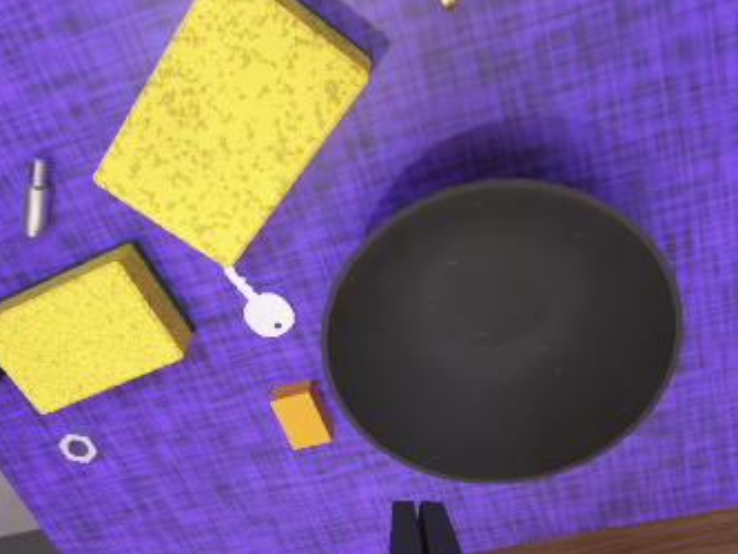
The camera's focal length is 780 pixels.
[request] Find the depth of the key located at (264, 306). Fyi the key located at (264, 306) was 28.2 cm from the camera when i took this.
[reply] 28.2 cm
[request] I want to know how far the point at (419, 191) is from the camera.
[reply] ~26.1 cm
